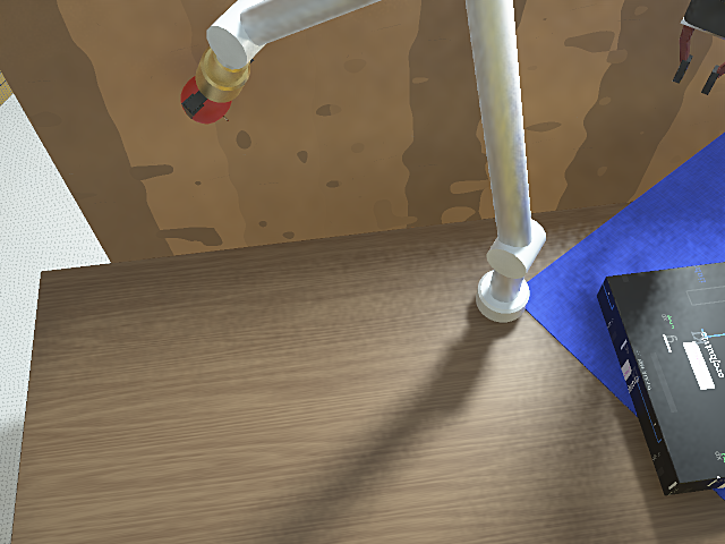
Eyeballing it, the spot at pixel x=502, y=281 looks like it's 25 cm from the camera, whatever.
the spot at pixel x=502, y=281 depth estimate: 100 cm
